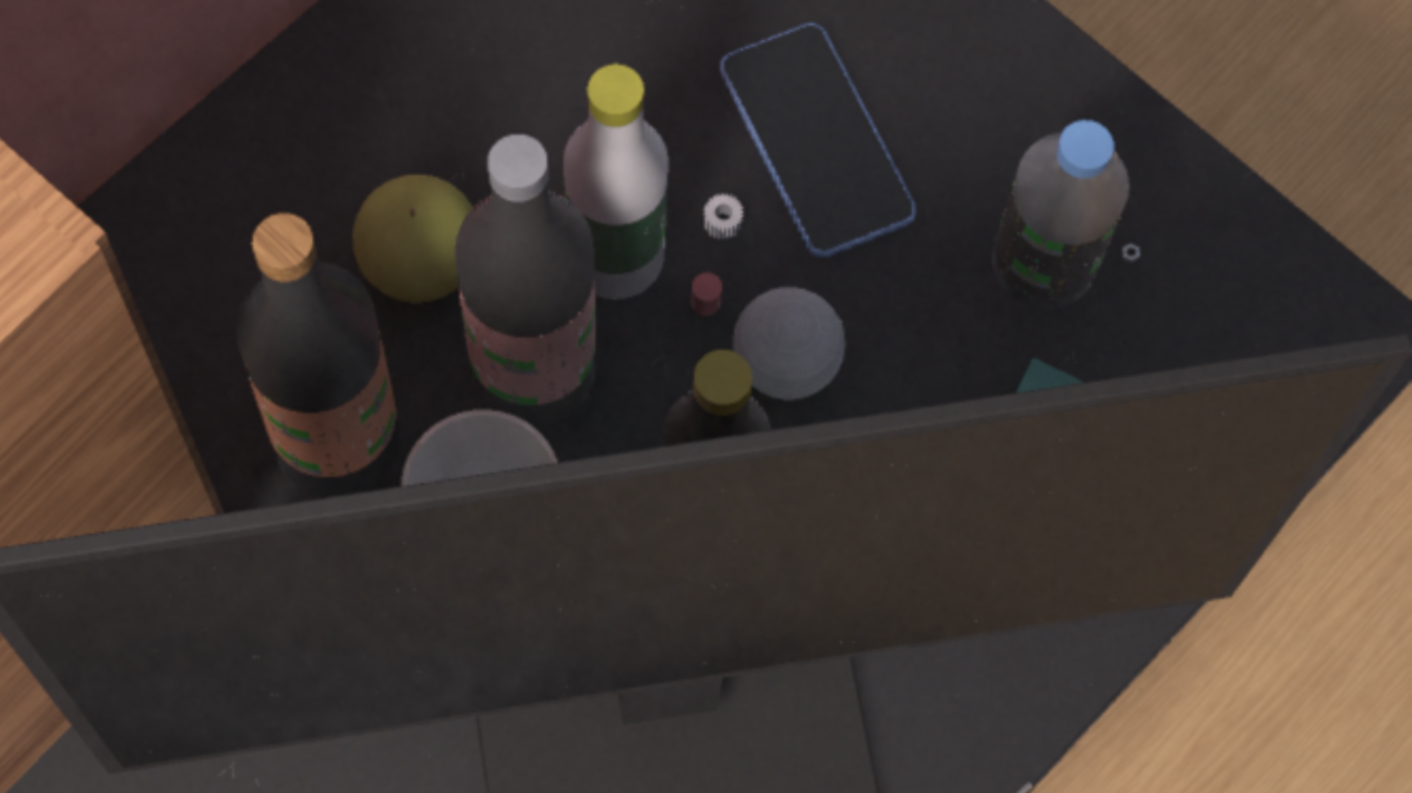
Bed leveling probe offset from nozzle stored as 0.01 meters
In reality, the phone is 0.07 meters wide.
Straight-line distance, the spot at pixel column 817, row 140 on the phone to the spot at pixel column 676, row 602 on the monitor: 0.48 meters.
